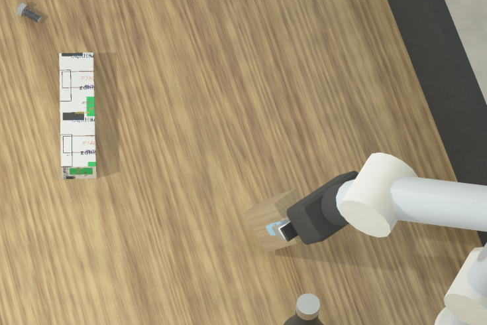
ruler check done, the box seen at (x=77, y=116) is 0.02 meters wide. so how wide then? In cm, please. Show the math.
True size ≈ 2.0 cm, as given
Answer: 2.0 cm
